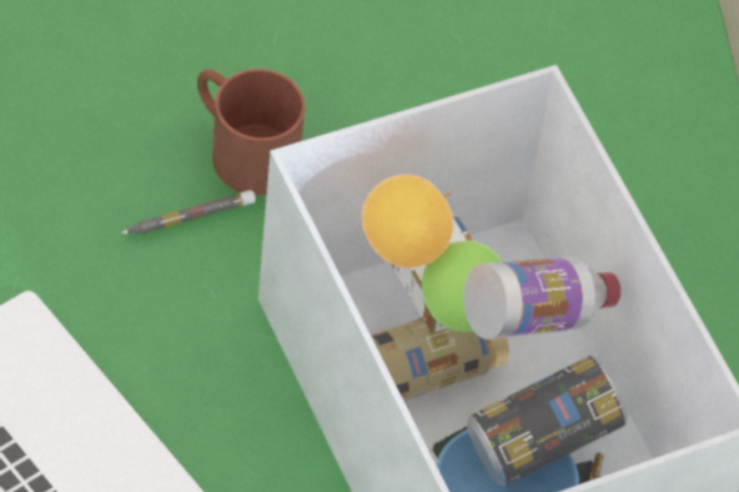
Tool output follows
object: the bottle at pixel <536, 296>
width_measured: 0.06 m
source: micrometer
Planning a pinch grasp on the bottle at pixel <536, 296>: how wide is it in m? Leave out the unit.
0.06
